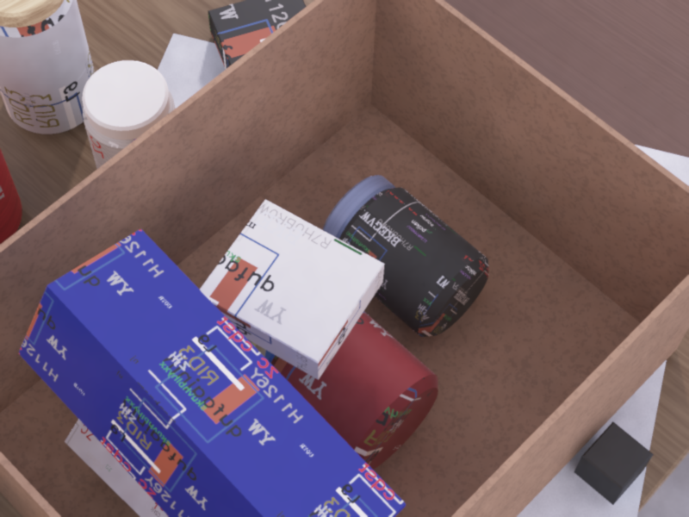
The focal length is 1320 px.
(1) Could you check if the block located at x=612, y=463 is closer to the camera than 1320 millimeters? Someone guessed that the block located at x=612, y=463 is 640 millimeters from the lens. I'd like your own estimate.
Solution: Yes
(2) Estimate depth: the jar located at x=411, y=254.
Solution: ~882 millimeters
